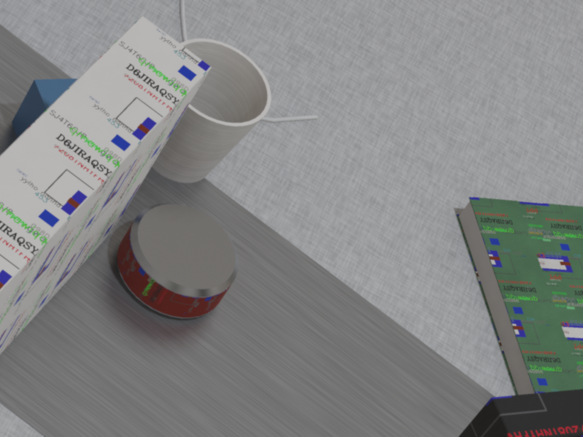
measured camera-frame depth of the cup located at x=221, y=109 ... 1.97 meters.
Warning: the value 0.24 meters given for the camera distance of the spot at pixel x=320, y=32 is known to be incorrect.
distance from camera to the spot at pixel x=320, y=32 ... 2.13 meters.
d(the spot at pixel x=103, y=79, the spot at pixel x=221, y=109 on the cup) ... 0.27 meters.
